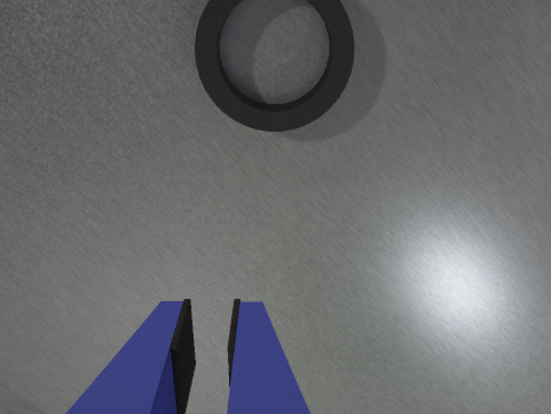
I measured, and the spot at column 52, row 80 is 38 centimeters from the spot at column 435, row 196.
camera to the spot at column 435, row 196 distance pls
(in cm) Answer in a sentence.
The depth is 50.8 cm.
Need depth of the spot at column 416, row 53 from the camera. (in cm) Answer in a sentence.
The depth is 45.4 cm.
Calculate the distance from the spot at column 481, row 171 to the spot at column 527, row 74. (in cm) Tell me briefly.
Straight line: 9.6 cm.
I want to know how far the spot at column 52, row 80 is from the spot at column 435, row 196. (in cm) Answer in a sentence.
You said it's 38 cm.
